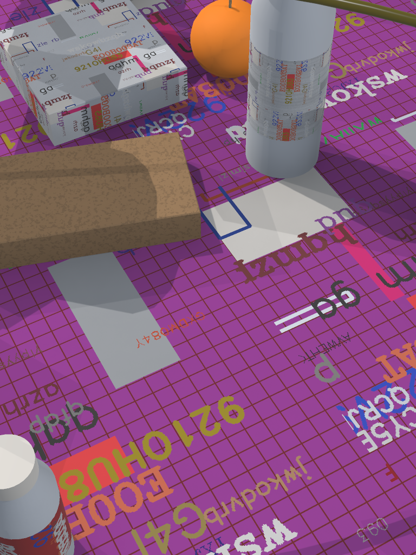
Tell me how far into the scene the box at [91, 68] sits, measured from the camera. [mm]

758 millimetres

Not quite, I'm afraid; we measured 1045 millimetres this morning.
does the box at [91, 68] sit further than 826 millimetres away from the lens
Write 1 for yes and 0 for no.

1

